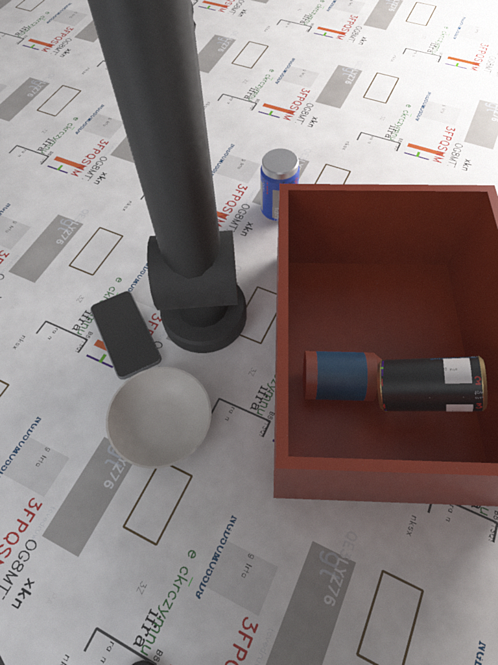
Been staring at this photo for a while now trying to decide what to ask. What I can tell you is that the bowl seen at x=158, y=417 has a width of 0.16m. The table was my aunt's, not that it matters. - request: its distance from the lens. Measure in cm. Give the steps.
Real span = 16.0 cm (your figure)
Edge pixels: (106, 417), (211, 417)
Span in the image = 211 - 106 = 105 px
Focal length ≈ 470 px
Distance = focal length * real span / span in the image = 470 * 16.0 / 105 = 71.6 cm
